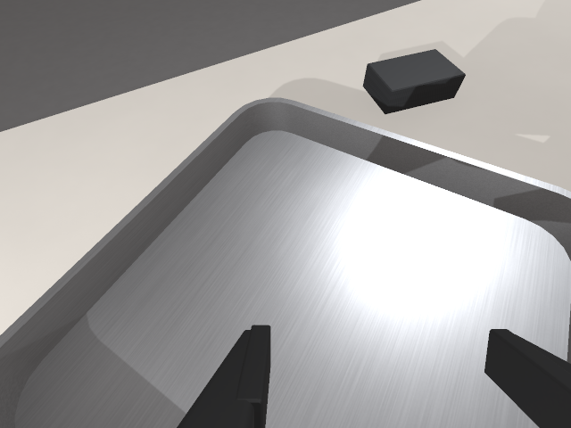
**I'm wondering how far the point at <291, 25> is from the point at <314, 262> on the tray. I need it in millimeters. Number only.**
1987

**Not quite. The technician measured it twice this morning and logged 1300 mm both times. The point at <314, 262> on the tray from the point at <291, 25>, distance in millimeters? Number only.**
1300

